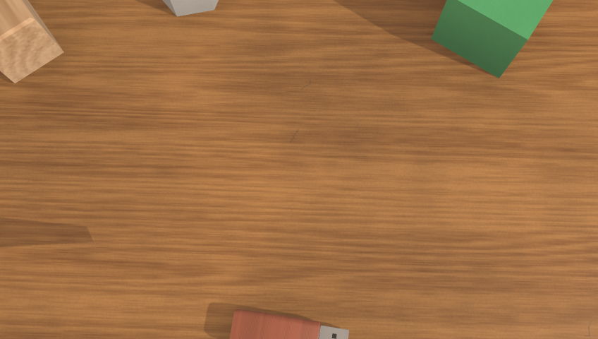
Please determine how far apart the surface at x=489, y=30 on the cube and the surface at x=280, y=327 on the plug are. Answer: About 15.2 centimetres
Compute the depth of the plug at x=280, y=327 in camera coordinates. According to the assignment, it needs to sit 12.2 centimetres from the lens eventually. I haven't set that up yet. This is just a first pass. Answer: About 23.3 centimetres
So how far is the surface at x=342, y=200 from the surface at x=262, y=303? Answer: About 5.7 centimetres
